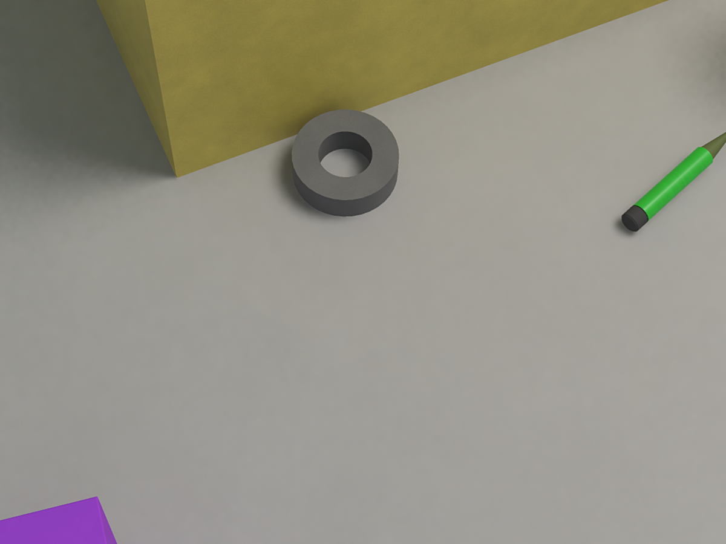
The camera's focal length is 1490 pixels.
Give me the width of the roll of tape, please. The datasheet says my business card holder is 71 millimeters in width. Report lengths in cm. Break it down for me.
Depth ≈ 87.5 cm
Opposite edges: (292, 162), (398, 162)
Apparent size = 398 - 292 = 106 px
Real size = depth × apparent size / focal length = 87.5 × 106 / 1490 = 6.2 cm
